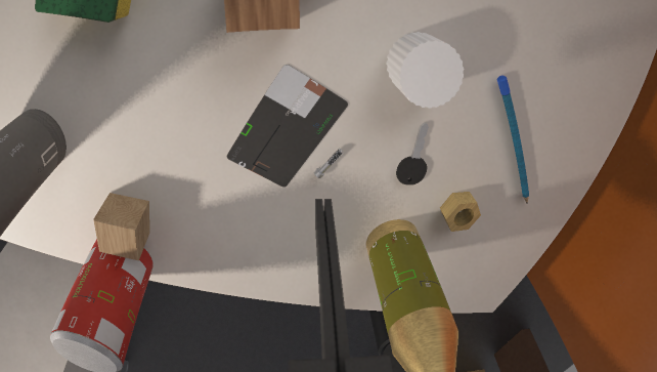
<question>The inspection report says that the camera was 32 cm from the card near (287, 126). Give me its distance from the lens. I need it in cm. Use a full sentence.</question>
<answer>Along the camera's viewing axis, the card near (287, 126) is 32 cm out.</answer>
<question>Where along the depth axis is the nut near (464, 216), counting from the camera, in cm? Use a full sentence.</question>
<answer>The camera depth at the nut near (464, 216) is 40.6 cm.</answer>
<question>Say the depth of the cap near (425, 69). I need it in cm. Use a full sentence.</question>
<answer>The cap near (425, 69) is at a depth of 26.3 cm.</answer>
